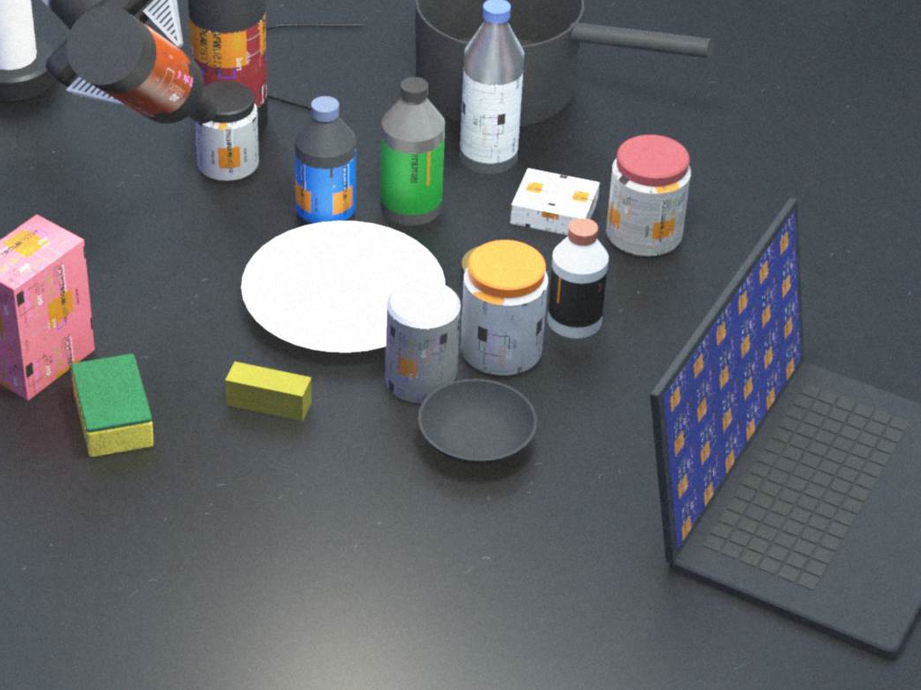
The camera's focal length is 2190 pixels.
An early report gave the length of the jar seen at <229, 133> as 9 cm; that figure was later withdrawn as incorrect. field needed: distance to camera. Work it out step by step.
Real size ≈ 11.4 cm
Edge pixels: (225, 81), (228, 180)
Size in pixels = √((228 − 225)² + (180 − 81)²) = 99 px
Distance from the camera = focal length × real size / size in pixels = 2190 × 11.4 / 99 = 252.2 cm
